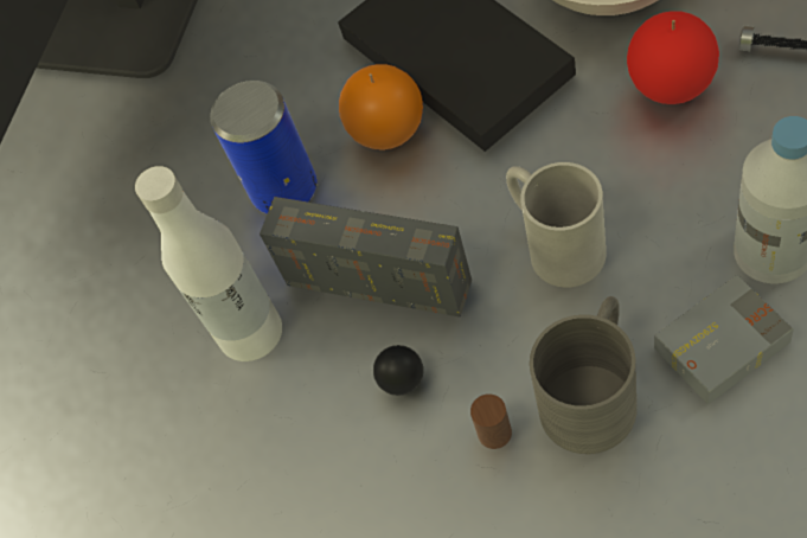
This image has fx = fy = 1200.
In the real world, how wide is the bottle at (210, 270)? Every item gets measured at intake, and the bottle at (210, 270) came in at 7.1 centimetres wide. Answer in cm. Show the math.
True size ≈ 7.1 cm (your figure)
There's nothing to calculate: the width is 7.1 cm.
